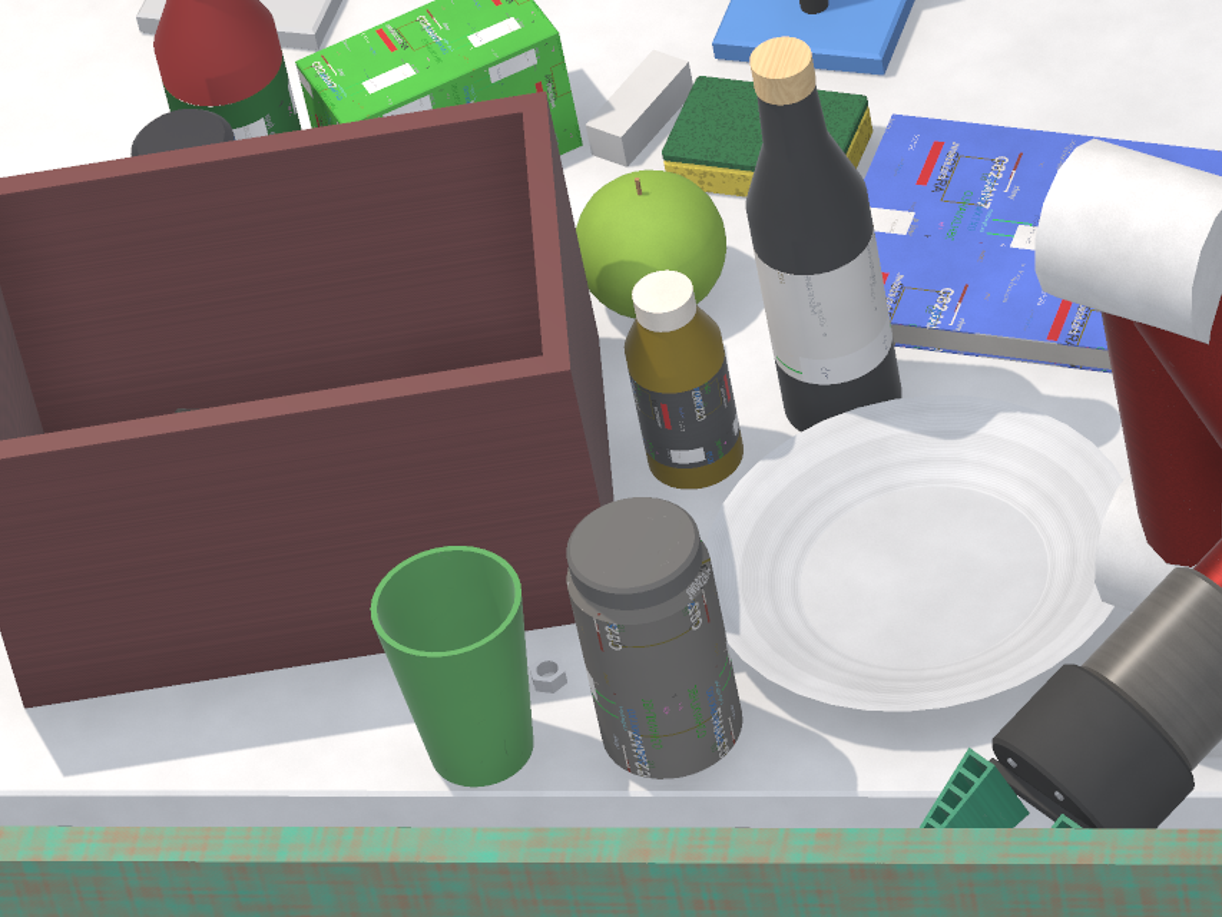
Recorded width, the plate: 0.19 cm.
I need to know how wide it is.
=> 0.19 cm can't be right. It looks like about 0.19 m.
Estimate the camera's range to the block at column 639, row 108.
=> ~3.69 m
